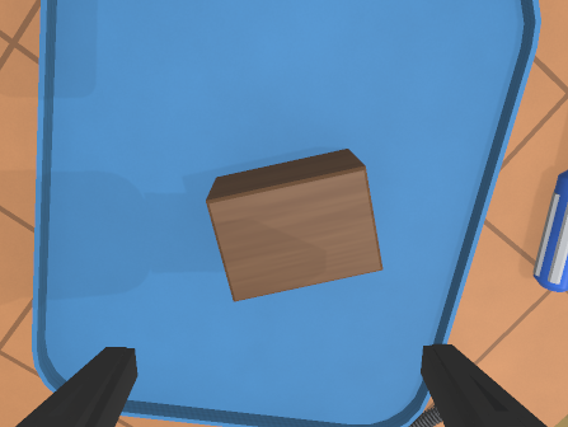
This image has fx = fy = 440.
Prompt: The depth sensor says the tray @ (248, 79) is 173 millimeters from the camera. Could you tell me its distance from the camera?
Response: 173 millimeters

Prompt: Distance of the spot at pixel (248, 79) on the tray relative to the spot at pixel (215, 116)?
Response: 20 millimeters

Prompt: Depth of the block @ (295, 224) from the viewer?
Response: 155 millimeters

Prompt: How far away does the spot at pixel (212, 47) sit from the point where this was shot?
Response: 169 millimeters

